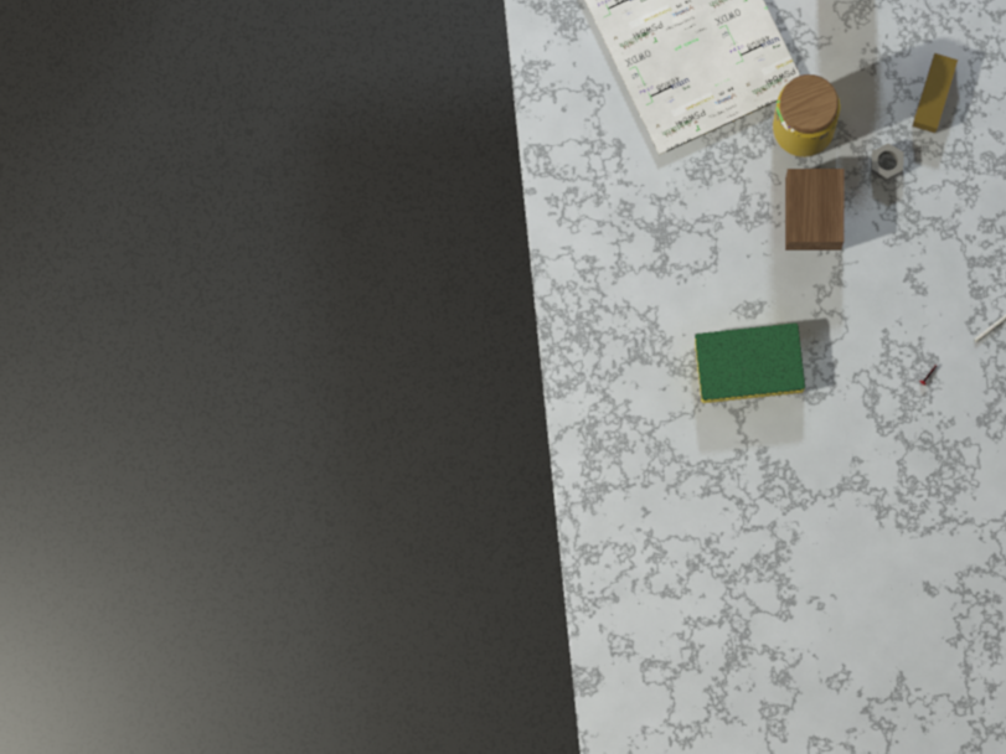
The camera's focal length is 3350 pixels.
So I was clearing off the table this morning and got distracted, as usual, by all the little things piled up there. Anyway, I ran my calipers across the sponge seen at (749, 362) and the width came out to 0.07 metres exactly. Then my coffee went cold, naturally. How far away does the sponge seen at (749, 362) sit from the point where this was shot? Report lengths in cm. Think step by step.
Actual size = 7.0 cm (from the question)
Opposite edges: (746, 329), (753, 397)
Size in pixels = sqrt((753 - 746)^2 + (397 - 329)^2) = 68 px
Depth = focal length * actual size / size in pixels = 3350 * 7.0 / 68 = 344.9 cm
